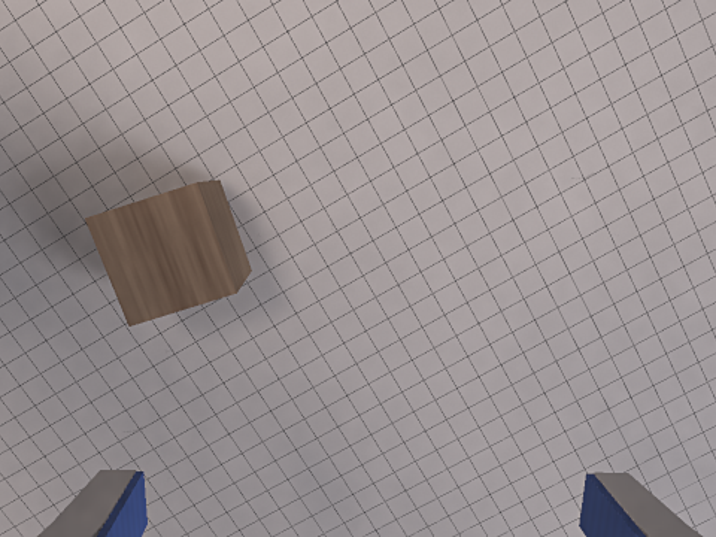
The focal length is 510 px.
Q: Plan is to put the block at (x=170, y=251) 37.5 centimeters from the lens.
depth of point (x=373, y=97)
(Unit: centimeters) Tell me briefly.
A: Somewhere near 20.6 centimeters.
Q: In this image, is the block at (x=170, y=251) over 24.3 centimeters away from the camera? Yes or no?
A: No.
